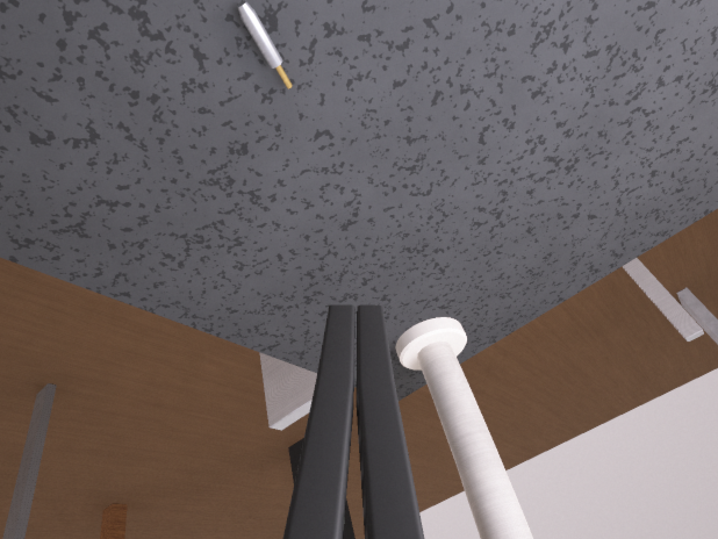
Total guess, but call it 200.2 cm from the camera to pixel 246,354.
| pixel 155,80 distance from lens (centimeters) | 28.4 |
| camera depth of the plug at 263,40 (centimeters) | 27.4 |
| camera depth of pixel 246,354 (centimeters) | 196 |
